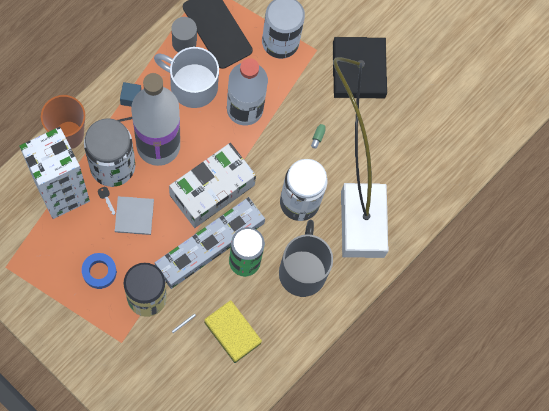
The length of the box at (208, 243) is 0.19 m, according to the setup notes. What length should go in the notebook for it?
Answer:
0.19 m
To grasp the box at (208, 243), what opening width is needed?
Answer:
0.05 m
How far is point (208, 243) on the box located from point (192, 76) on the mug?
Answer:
0.31 m
